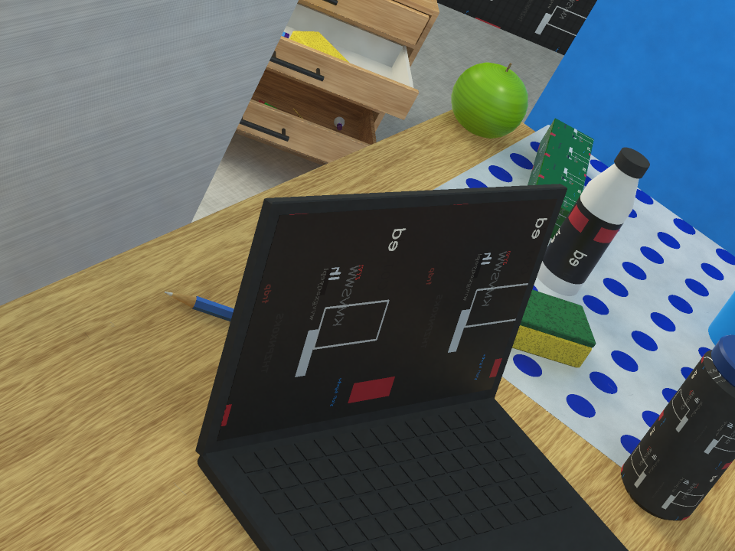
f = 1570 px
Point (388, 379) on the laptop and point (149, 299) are 0.191 metres apart.
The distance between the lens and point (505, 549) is 1.119 metres.
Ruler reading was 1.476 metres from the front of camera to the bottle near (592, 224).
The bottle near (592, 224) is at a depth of 1.476 metres.
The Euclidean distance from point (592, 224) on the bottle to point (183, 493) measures 0.572 metres.
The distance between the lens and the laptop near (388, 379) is 1.185 metres.
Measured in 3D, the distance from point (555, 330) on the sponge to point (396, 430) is 0.25 metres.
